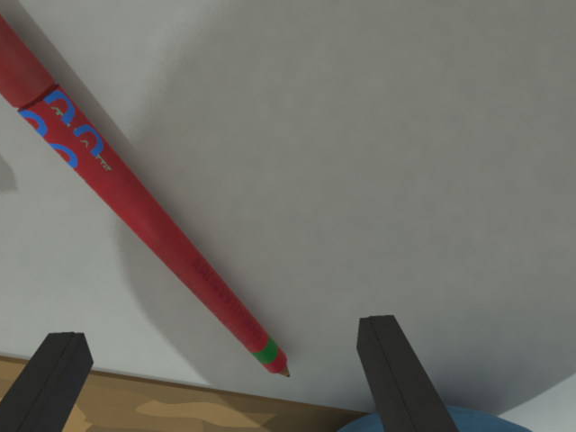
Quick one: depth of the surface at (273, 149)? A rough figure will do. About 8 centimeters.
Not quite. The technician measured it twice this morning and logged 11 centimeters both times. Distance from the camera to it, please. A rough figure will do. 11 centimeters.
